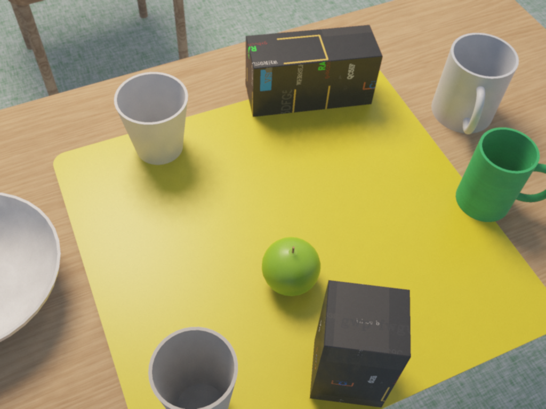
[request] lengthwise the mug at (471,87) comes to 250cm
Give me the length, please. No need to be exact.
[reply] It looks closer to 13cm, so I'd double-check that 250cm.
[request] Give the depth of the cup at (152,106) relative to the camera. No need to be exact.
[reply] 79cm
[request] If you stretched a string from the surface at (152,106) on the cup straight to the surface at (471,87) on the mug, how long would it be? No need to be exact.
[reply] 40cm
